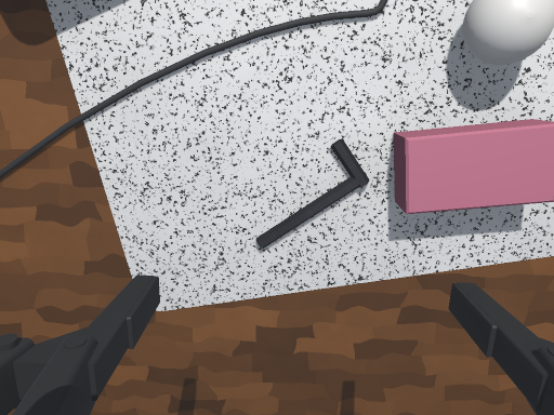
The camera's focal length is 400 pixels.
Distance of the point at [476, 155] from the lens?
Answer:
Looks like 0.222m.
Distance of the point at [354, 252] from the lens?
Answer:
Close to 0.274m.
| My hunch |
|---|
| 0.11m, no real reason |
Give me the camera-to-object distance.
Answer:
Around 0.274m.
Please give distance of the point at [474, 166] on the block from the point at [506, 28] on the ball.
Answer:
Approximately 0.071m.
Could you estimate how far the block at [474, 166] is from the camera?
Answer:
About 0.223m.
